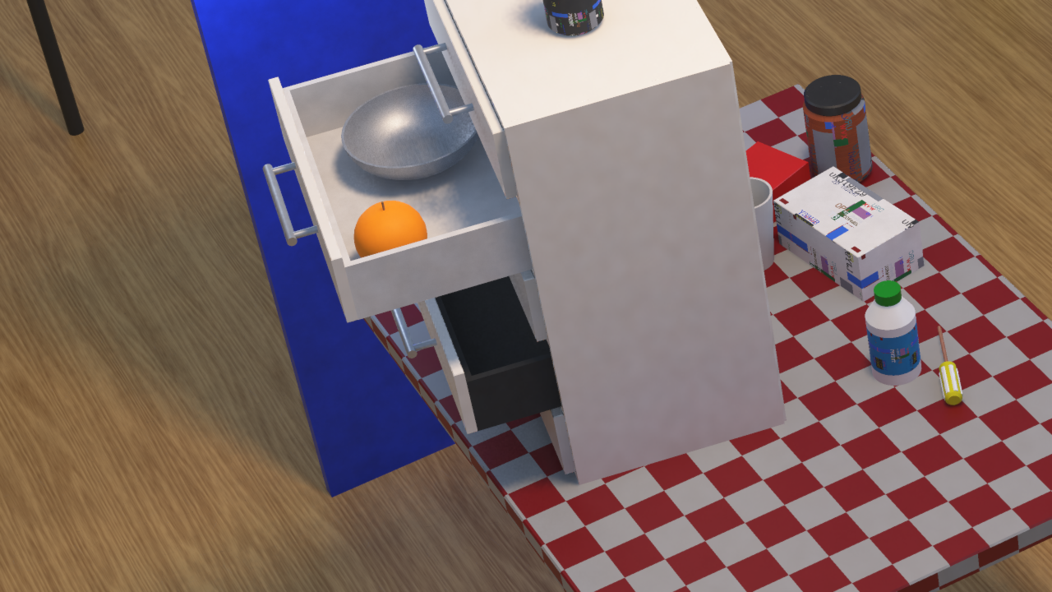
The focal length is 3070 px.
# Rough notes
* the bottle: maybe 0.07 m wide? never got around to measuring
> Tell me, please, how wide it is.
0.05 m.
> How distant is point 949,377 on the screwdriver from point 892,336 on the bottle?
0.08 m.
